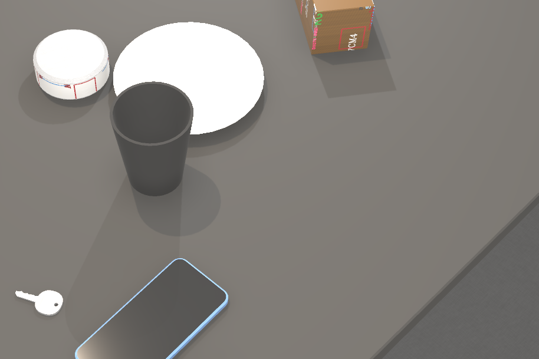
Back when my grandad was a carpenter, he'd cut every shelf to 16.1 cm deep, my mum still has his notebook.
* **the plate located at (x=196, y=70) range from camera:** 119.2 cm
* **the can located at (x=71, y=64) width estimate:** 8.3 cm
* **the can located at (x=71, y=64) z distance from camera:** 115.1 cm
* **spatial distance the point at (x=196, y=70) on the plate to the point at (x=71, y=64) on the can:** 14.6 cm
